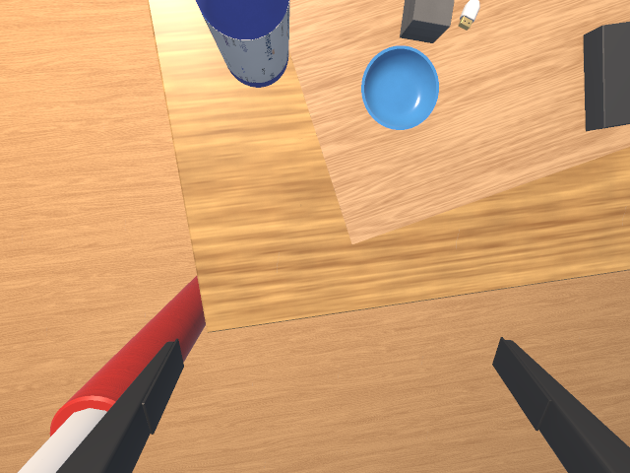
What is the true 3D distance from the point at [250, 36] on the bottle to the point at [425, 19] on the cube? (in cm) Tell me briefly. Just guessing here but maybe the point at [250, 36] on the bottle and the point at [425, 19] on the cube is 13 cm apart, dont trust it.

18.1 cm

